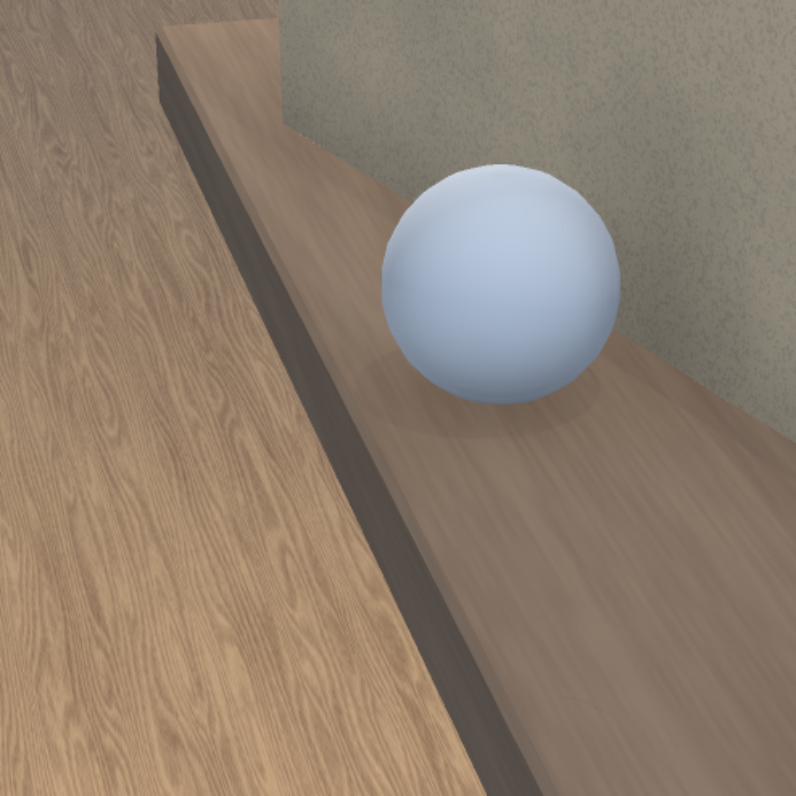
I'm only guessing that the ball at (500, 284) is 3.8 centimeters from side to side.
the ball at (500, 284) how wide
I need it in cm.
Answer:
5.5 centimetres or so.
